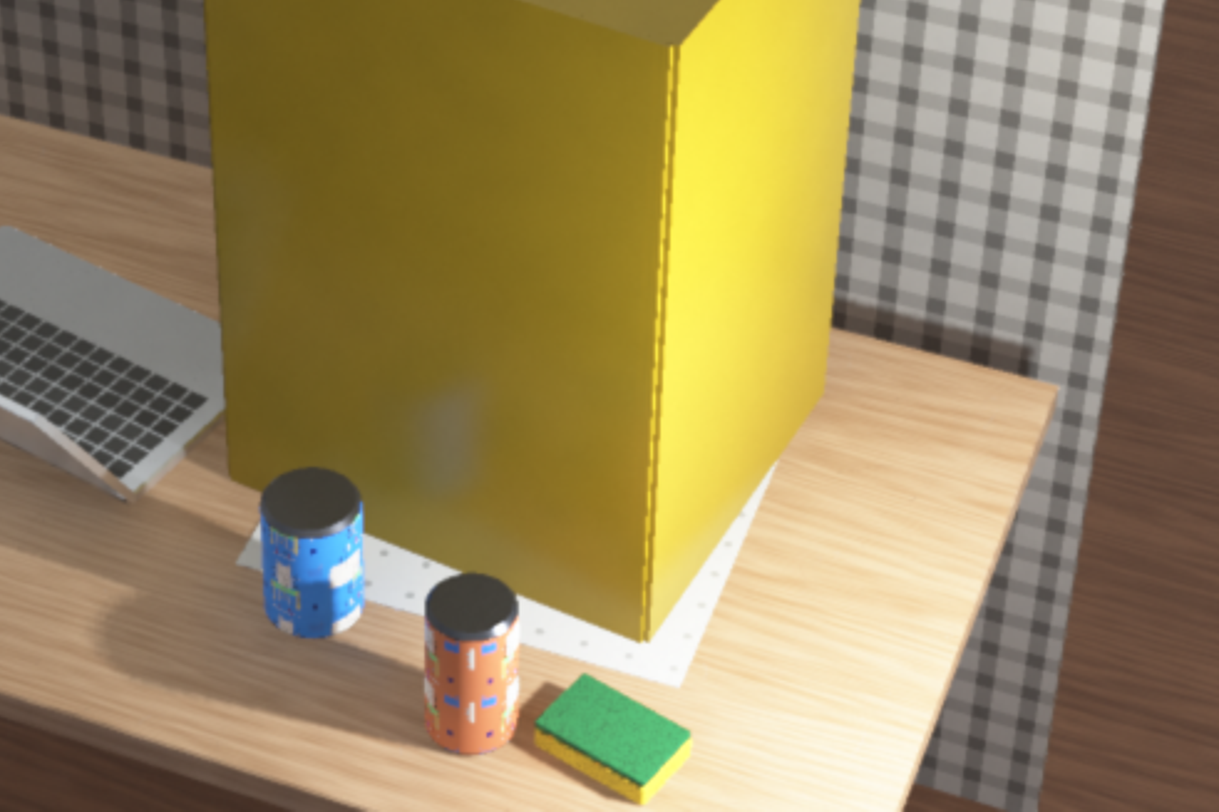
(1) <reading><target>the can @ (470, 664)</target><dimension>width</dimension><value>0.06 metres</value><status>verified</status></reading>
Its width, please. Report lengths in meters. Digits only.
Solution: 0.06
